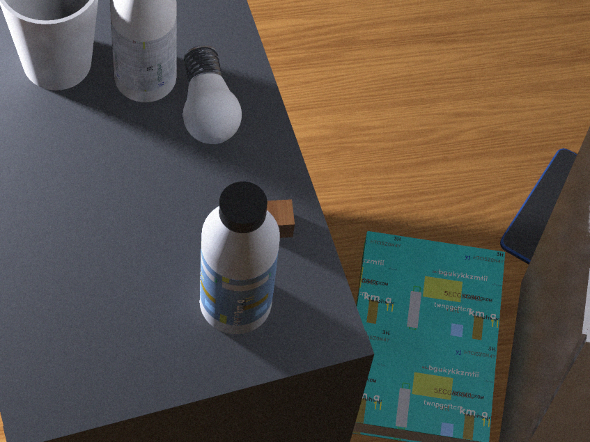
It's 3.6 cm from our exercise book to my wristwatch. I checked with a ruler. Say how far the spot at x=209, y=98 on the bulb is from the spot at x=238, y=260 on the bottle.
17.7 cm
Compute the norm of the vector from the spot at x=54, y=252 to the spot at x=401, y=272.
54.9 cm
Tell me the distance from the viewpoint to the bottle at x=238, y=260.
102.4 cm
